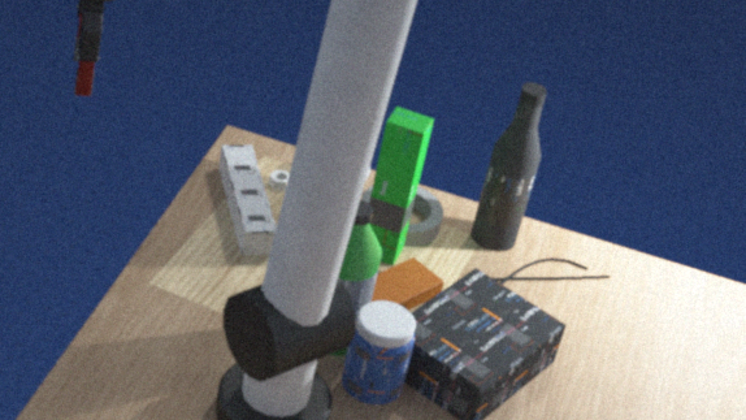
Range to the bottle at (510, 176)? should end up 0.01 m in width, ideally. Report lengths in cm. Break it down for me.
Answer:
Real size ≈ 5.7 cm
Opposite edges: (491, 160), (534, 173)
Apparent size = √((534 - 491)² + (173 - 160)²) = 45 px
Focal length ≈ 1470 px
Distance = focal length · real size / apparent size = 1470 · 5.7 / 45 = 186.2 cm
